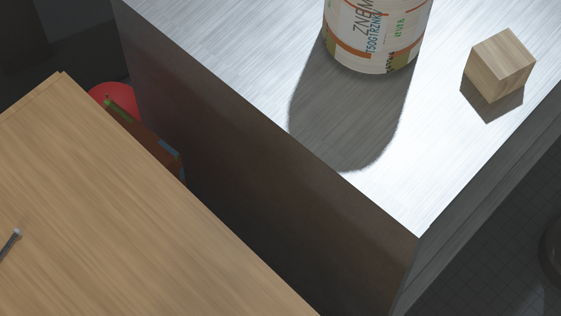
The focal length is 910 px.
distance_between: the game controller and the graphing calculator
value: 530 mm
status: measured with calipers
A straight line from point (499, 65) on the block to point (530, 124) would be 194 mm long.
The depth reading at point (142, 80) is 771 mm.
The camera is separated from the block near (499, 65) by 616 mm.
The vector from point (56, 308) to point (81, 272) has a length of 29 mm.
